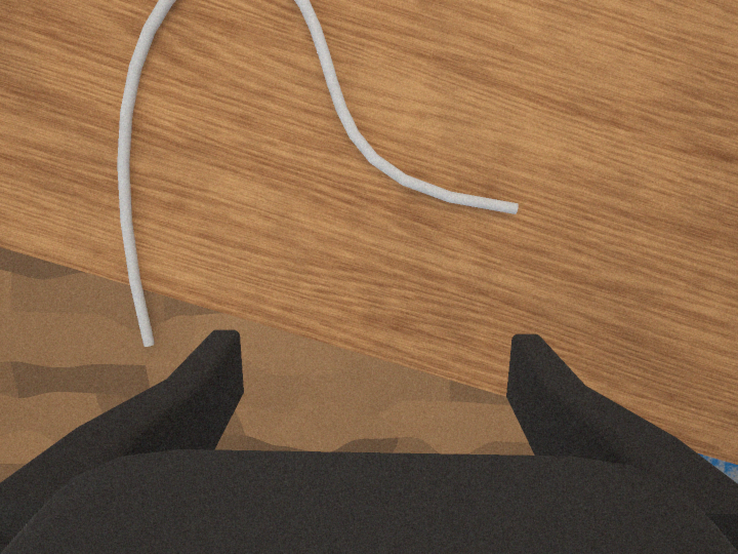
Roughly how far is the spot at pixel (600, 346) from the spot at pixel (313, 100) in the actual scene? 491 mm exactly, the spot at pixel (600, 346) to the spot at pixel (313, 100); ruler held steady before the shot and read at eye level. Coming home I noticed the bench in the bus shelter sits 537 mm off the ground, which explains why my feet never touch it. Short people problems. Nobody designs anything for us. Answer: 491 mm
